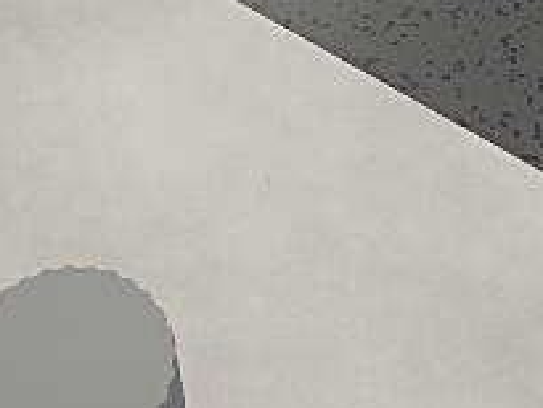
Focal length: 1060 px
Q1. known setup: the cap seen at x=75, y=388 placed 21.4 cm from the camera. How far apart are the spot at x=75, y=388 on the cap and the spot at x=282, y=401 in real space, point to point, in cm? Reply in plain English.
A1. Measured in 3D, the distance from the spot at x=75, y=388 on the cap to the spot at x=282, y=401 is 5 cm.

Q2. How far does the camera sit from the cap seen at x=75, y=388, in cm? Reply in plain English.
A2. The distance from the camera to the cap seen at x=75, y=388 is 21.4 cm.

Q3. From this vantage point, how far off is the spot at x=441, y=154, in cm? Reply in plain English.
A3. The distance between the lens and the spot at x=441, y=154 is 28 cm.

